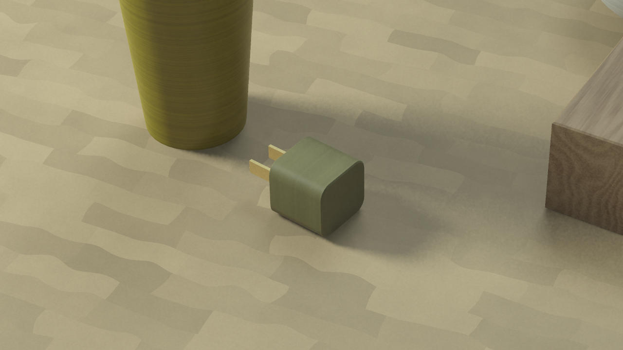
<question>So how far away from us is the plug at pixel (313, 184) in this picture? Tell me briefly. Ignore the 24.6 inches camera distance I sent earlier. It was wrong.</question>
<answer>28.1 inches from the camera.</answer>
